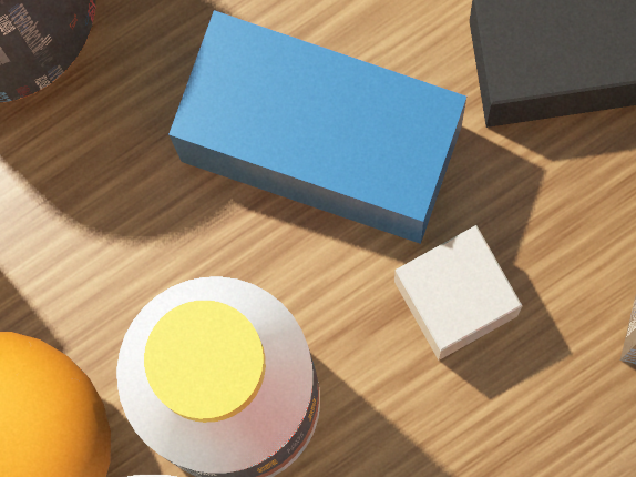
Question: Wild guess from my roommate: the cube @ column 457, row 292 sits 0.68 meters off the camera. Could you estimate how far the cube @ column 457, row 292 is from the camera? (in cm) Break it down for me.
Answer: Physical size ≈ 2.9 cm
Endpoints: (414, 316), (501, 268)
Size in pixels = √((501 - 414)² + (316 - 268)²) = 99 px
Focal length ≈ 2300 px
Distance from the camera = focal length × physical size / size in pixels = 2300 × 2.9 / 99 = 67.4 cm
